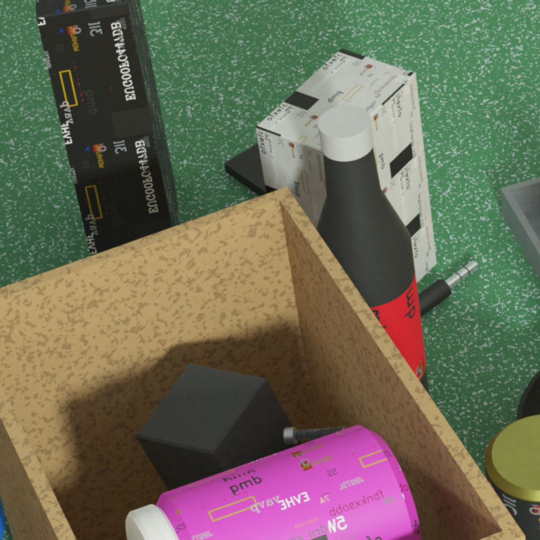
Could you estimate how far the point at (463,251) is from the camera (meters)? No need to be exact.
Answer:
1.7m.
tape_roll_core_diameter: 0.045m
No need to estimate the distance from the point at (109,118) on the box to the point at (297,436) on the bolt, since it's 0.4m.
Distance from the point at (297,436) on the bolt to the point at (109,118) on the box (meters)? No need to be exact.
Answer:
0.4m.
